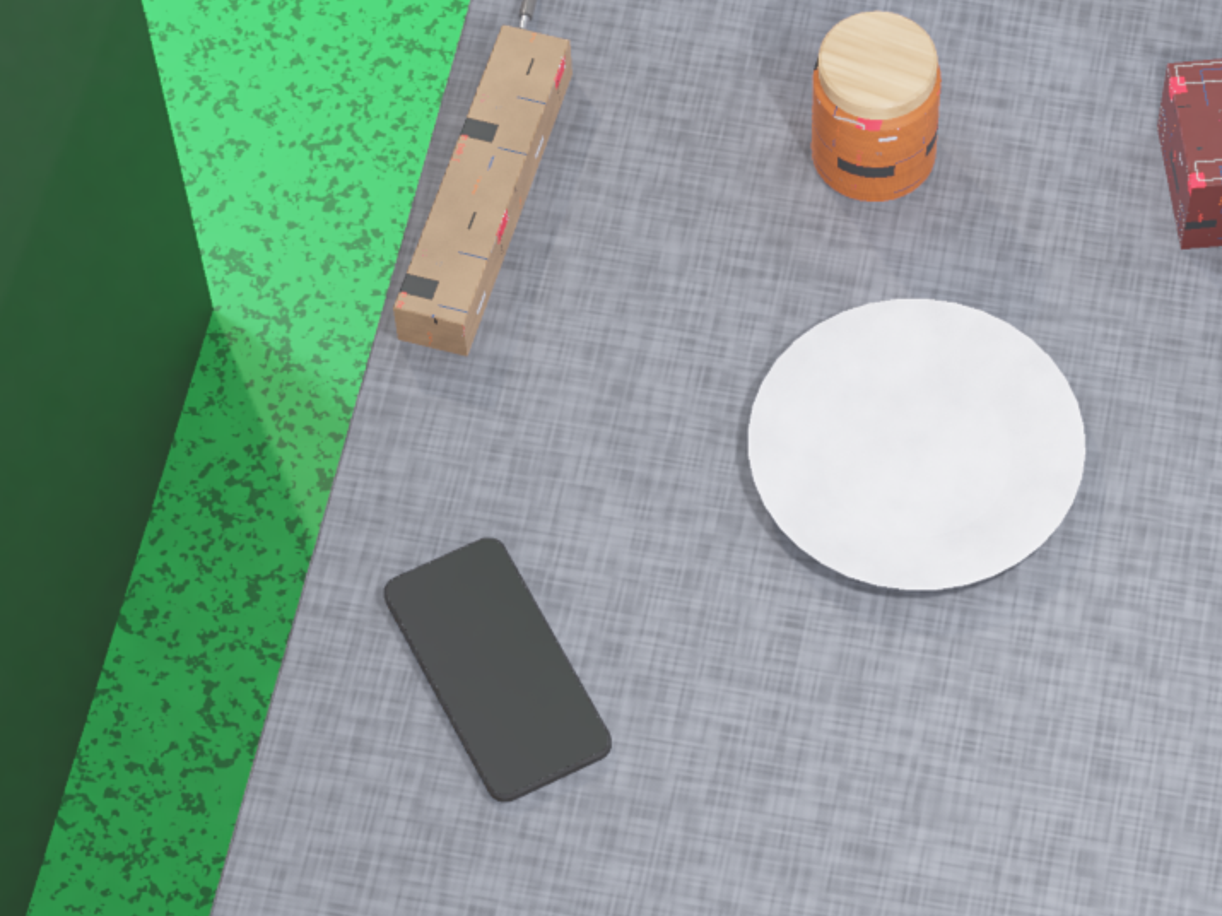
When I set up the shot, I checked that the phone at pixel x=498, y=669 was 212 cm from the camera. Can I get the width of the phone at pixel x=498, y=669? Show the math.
Depth = 212.0 cm (your figure)
Edges: (438, 700), (554, 637)
Apparent span = √((554 − 438)² + (700 − 637)²) = 132 px
Focal length ≈ 3850 px
Physical span = depth × apparent span / focal length = 212.0 × 132 / 3850 = 7.3 cm
